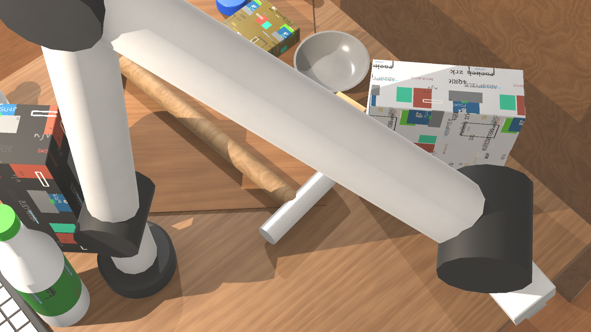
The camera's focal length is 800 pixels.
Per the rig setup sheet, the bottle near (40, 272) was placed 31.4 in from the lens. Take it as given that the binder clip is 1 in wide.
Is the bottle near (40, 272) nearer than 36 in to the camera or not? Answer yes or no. yes
